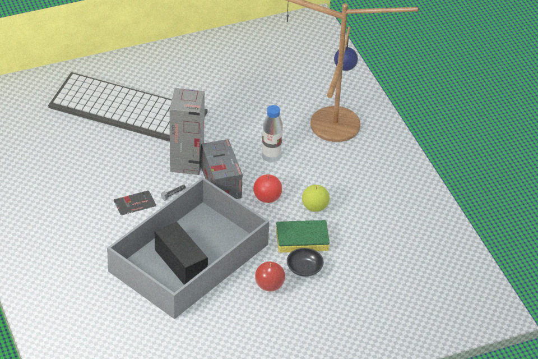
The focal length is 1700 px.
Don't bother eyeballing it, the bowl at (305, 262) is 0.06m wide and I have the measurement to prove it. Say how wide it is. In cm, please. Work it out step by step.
True size = 6.0 cm (given)
Answer: 6.0 cm
